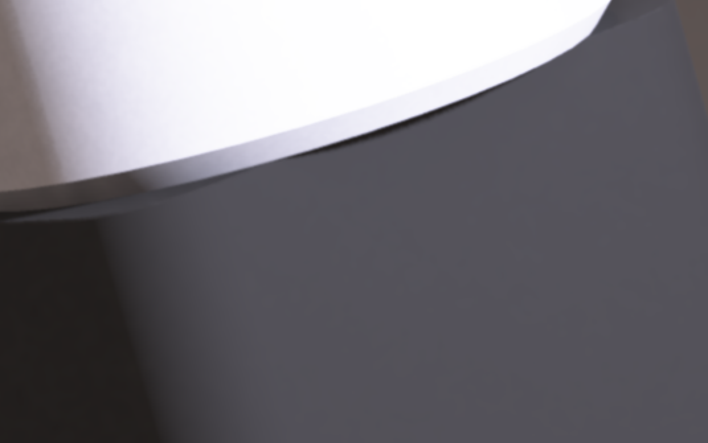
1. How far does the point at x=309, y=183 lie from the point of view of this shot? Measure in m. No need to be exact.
0.7 meters.
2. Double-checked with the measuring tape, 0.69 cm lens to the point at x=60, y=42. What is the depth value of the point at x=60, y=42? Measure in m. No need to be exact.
It looks closer to 0.69 meters, so I'd double-check that 0.69 cm.
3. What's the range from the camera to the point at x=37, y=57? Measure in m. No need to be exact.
0.7 meters.
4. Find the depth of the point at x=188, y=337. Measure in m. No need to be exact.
0.69 meters.
